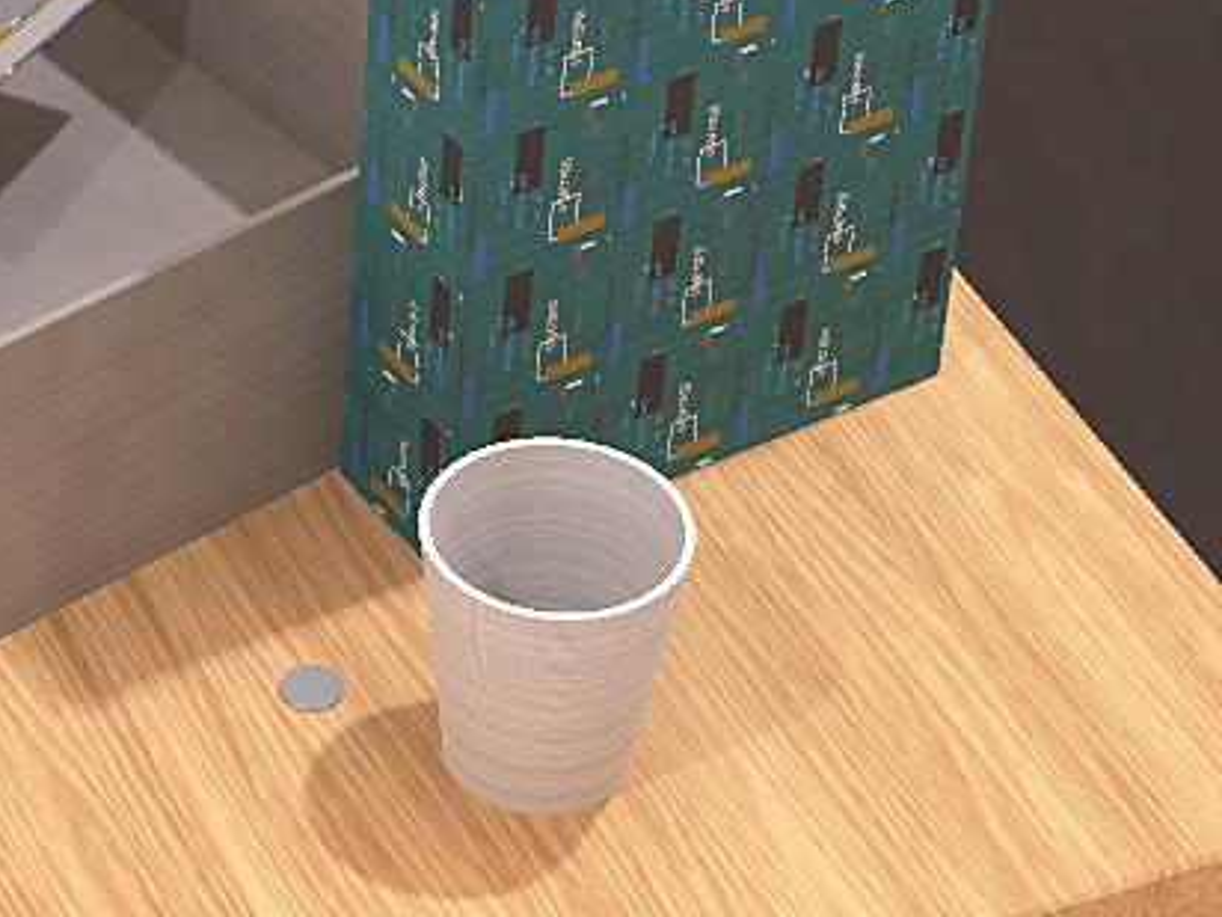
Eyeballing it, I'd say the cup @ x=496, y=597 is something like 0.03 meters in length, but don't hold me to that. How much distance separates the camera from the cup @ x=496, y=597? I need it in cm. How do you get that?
True size ≈ 11.4 cm
Edge pixels: (477, 798), (583, 442)
Size in the image = sqrt((583 - 477)^2 + (798 - 442)^2) = 371 px
Focal length ≈ 6250 px
Distance = focal length * true size / size in the image = 6250 * 11.4 / 371 = 192.0 cm
